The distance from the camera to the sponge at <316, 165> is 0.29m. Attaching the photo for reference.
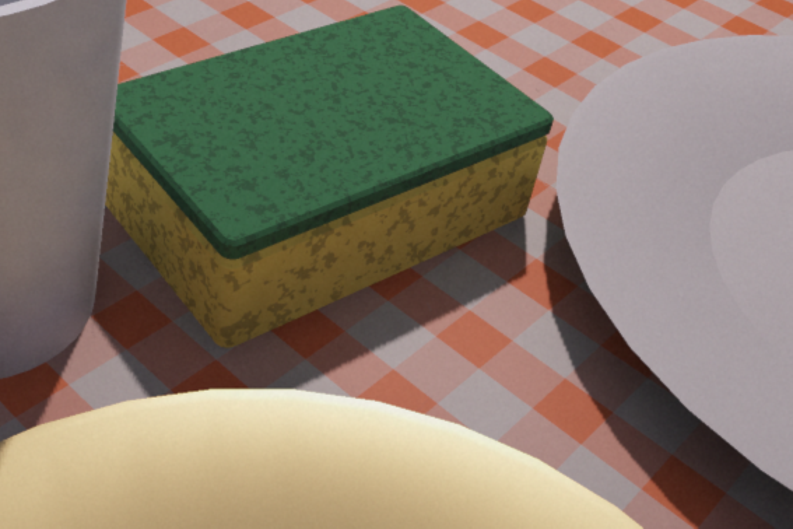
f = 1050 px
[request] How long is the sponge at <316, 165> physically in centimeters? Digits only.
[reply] 12.6
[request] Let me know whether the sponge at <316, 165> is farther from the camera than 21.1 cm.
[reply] Yes.
